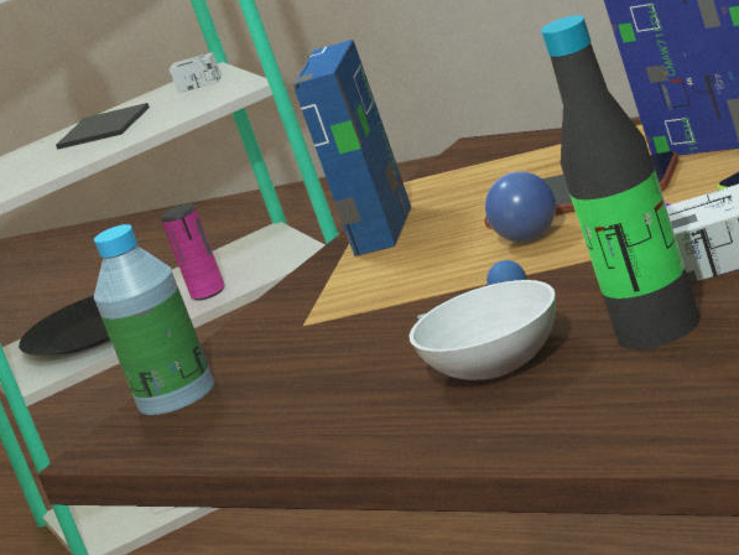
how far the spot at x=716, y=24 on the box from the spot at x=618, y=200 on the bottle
approximately 36cm

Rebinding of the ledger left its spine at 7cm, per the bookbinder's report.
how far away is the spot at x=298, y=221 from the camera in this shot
approximately 473cm

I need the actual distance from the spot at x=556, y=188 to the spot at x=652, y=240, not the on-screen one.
approximately 37cm

